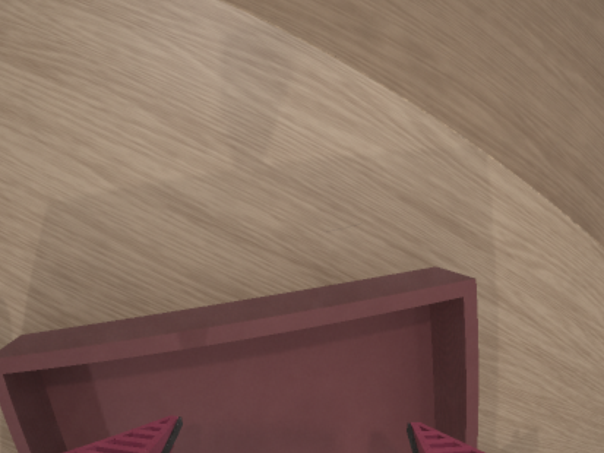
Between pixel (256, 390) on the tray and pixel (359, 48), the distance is 85.1 cm.
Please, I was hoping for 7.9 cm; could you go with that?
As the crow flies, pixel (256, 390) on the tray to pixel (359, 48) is 85.1 cm.
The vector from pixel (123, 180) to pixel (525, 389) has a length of 27.1 cm.
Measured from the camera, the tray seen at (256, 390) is 21.4 cm away.
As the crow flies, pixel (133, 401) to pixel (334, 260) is 12.8 cm.
